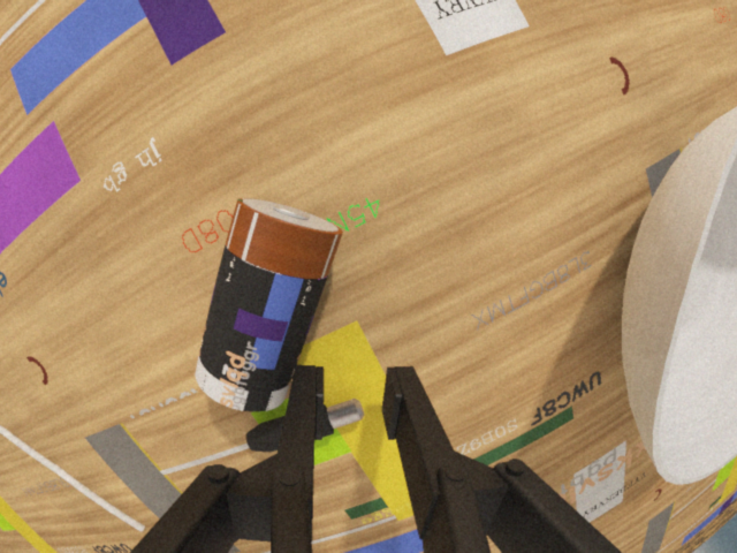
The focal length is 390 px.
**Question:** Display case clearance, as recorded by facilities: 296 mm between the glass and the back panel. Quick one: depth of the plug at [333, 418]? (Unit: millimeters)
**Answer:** 142

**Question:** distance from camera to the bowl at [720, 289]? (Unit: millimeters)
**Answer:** 158

